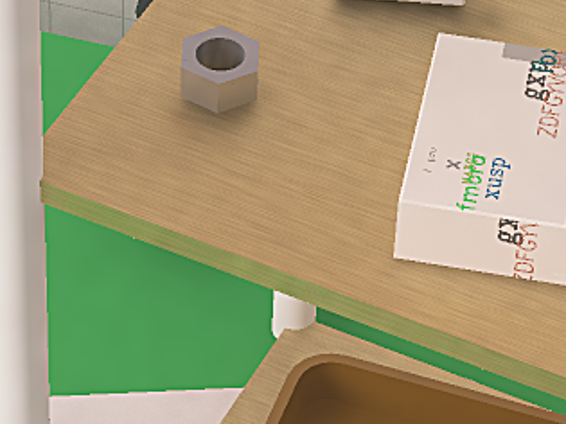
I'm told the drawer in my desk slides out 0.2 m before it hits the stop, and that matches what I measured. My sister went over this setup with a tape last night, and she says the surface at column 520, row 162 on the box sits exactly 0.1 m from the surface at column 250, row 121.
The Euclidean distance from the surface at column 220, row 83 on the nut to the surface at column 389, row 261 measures 0.088 m.
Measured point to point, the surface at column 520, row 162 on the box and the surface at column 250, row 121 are 0.1 m apart.
